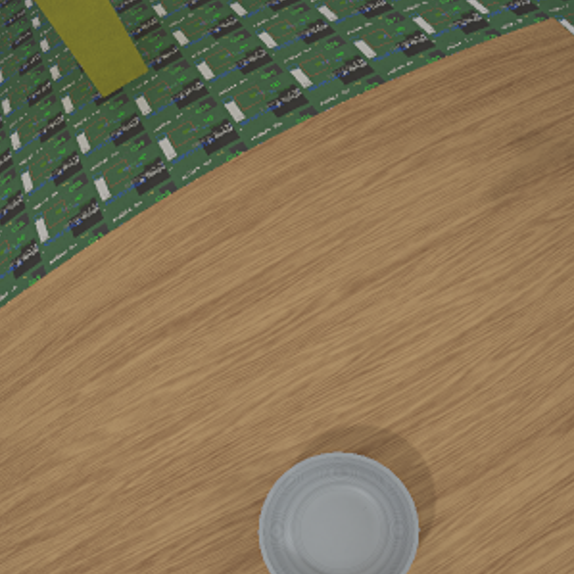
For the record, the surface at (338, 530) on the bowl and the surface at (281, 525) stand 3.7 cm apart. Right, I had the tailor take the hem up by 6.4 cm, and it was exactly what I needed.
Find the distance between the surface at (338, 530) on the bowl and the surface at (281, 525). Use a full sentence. The straight-line distance between the surface at (338, 530) on the bowl and the surface at (281, 525) is 3.7 cm.
